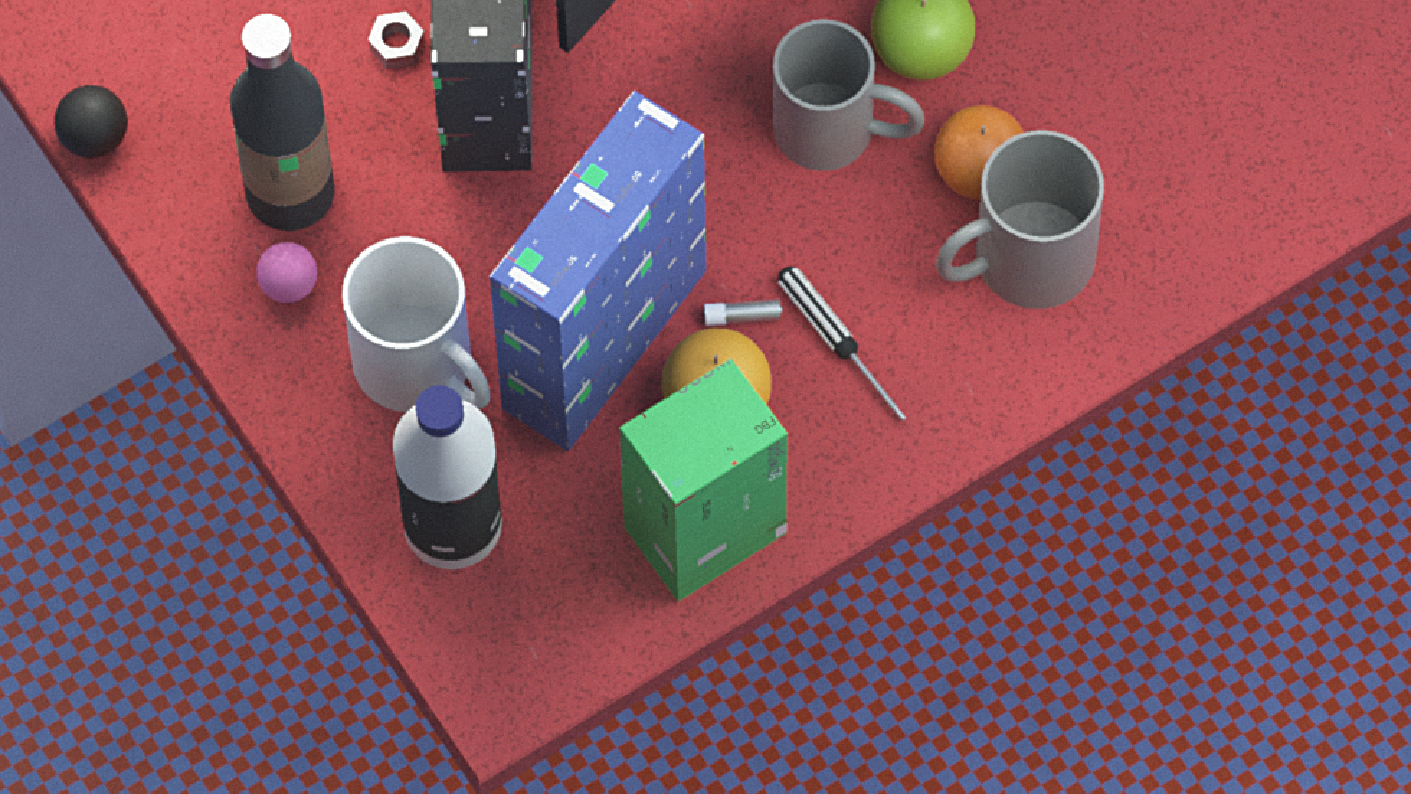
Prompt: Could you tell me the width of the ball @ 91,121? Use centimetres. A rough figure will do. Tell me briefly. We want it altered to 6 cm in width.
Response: Something like 5 cm.

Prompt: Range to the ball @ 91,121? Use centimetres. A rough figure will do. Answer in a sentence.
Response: Its depth is about 435 cm.

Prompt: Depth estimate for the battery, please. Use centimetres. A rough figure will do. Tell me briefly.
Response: Looks like 433 cm.

